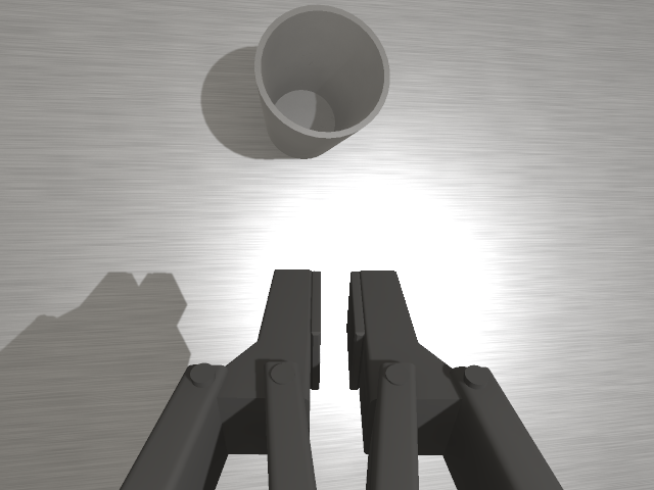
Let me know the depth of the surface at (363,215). About 31.8 cm.
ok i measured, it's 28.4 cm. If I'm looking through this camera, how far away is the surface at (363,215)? 28.4 cm.
